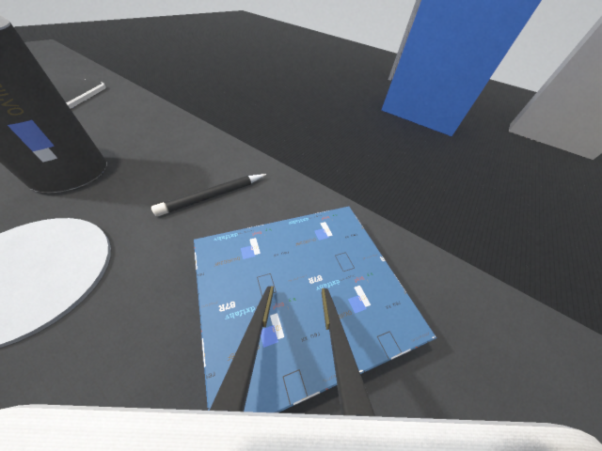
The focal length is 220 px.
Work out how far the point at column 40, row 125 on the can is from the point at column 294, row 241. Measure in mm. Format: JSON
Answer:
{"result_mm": 220}
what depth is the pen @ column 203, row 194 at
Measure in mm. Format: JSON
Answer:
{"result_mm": 217}
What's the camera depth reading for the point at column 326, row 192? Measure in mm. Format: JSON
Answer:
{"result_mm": 249}
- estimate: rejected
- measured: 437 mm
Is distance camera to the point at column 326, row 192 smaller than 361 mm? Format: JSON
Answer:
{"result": false}
